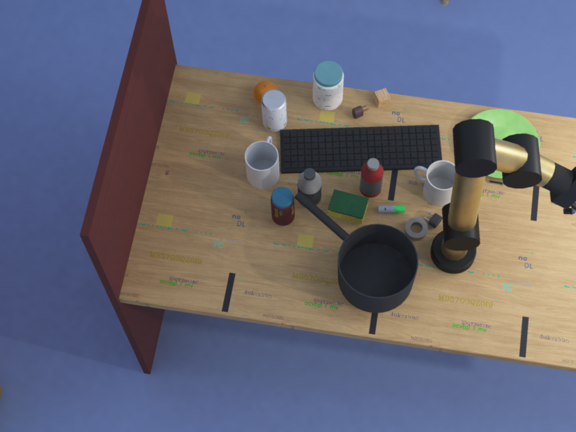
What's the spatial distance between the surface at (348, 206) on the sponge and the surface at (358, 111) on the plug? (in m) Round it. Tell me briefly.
~0.3 metres
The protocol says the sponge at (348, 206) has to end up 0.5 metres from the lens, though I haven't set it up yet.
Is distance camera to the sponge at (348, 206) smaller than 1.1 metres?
no
